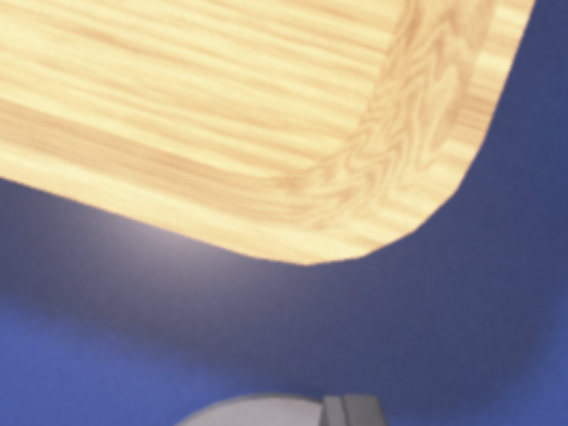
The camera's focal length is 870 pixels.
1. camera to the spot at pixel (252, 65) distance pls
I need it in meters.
around 0.241 m
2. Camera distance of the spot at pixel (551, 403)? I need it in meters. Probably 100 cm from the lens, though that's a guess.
around 0.275 m
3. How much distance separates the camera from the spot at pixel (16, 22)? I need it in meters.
around 0.23 m
